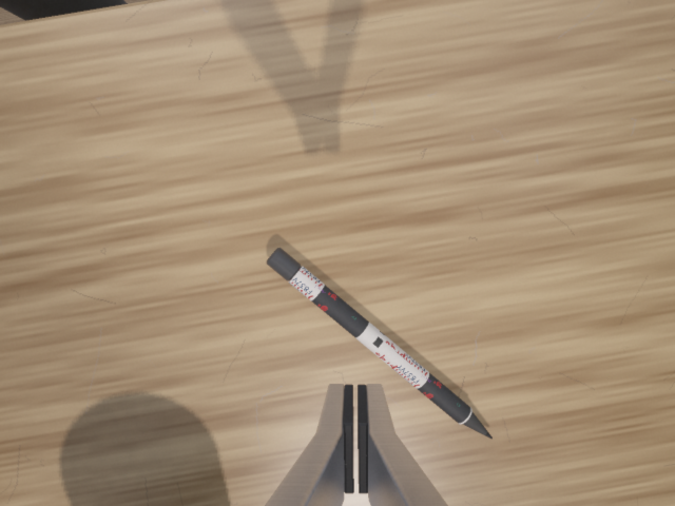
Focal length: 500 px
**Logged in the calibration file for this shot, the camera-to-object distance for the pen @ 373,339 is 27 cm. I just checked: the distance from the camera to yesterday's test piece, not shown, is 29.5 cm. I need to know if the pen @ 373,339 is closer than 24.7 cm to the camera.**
nope

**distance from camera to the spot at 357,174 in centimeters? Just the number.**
26.8

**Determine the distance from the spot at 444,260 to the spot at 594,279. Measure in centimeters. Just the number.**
8.6

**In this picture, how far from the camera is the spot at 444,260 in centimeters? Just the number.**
27.7

